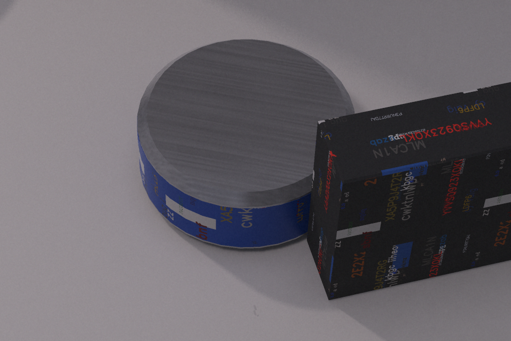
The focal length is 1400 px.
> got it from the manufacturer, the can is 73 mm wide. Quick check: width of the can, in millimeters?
73
